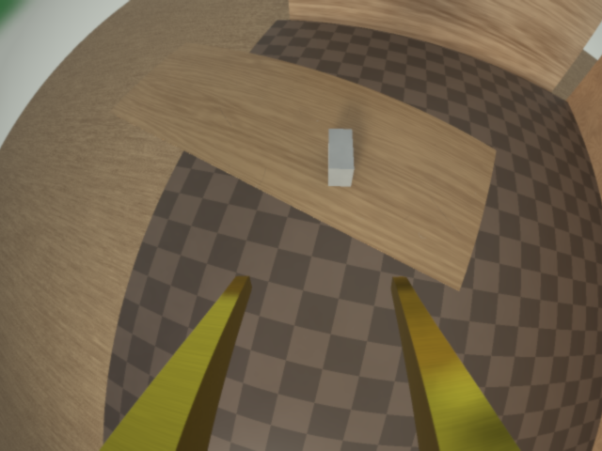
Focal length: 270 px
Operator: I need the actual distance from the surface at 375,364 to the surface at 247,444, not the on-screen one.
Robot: 17.3 cm
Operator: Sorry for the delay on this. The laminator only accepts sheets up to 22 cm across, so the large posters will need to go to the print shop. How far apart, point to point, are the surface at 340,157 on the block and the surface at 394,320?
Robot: 19.2 cm
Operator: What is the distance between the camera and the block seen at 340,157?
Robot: 29.6 cm
